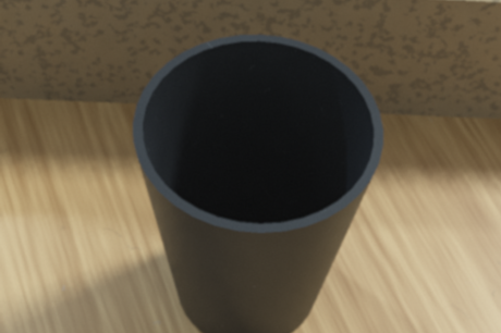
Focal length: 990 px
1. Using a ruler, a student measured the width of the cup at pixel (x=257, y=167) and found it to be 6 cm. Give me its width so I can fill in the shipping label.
6 cm.
